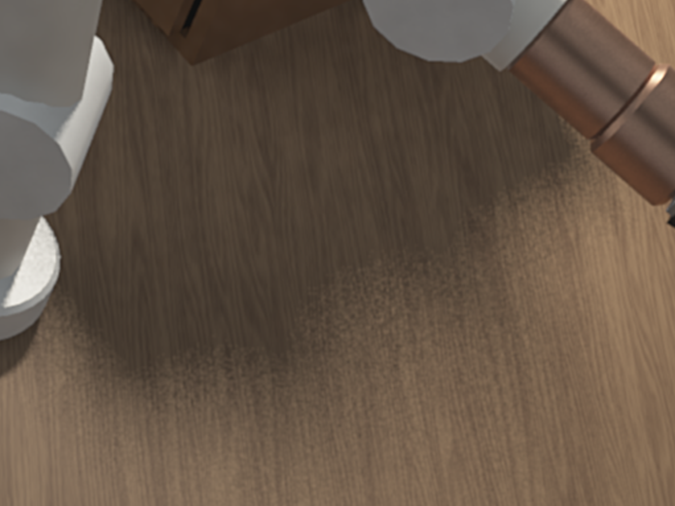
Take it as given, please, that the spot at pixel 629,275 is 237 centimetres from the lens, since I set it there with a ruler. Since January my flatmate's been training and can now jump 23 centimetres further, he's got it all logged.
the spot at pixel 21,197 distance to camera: 202 centimetres
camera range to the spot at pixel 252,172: 231 centimetres
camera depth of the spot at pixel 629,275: 237 centimetres
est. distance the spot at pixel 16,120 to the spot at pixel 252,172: 36 centimetres
